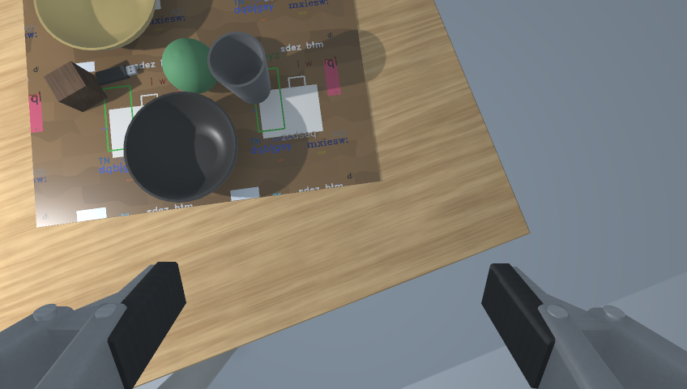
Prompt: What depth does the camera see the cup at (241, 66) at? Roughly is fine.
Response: ~42 cm

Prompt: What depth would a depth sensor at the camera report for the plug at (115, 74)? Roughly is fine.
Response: ~43 cm

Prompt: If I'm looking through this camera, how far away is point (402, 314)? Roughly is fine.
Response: ~114 cm

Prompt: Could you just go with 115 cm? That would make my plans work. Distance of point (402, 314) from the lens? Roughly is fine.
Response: ~114 cm

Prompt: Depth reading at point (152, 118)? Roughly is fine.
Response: ~40 cm

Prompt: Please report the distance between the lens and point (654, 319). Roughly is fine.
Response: ~116 cm

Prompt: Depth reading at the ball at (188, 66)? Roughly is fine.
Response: ~38 cm

